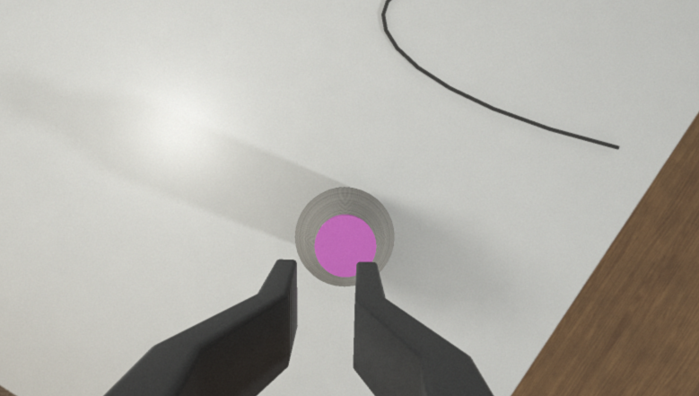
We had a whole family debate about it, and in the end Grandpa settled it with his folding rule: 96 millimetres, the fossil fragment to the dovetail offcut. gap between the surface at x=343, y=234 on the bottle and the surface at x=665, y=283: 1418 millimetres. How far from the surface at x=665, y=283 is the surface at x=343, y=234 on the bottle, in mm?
1418 millimetres
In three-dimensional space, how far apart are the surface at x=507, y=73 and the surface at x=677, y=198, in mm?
around 1153 millimetres
